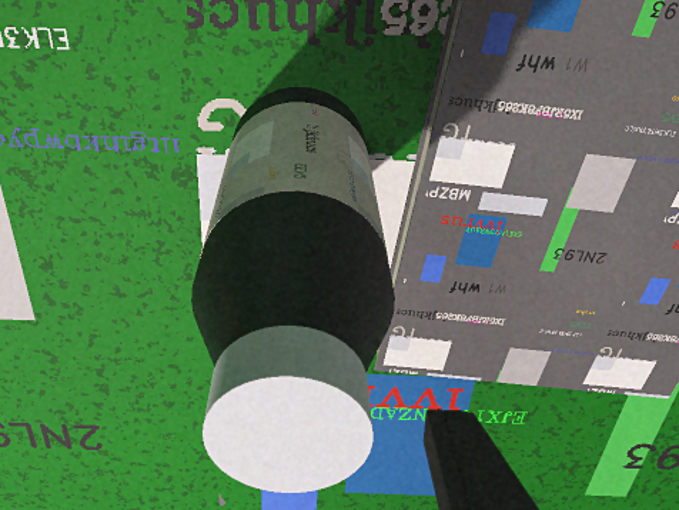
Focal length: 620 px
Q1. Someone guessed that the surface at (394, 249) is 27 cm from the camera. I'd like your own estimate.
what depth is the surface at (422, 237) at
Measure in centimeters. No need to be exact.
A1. 22

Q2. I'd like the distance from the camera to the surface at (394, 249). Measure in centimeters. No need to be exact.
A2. 24

